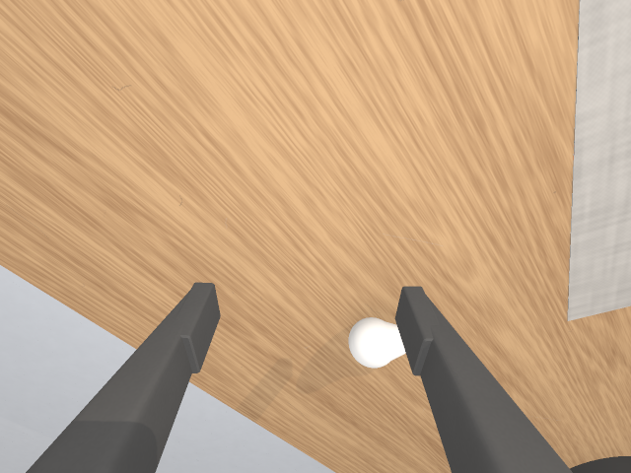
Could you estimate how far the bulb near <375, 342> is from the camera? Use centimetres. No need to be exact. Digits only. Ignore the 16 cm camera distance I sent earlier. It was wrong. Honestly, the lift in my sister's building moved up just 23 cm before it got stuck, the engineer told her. 14
